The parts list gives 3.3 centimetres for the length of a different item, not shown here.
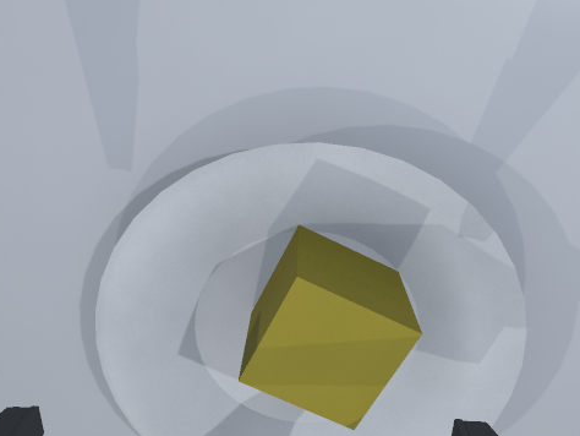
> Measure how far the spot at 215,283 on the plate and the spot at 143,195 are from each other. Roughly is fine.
4 centimetres
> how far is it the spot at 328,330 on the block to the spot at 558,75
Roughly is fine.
10 centimetres
